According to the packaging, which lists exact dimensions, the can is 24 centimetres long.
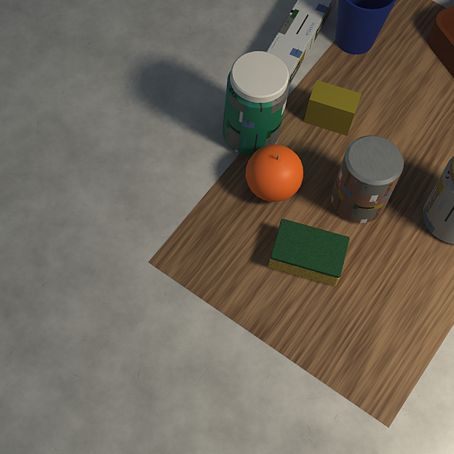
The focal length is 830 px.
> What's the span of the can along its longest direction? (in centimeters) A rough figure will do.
24 centimetres
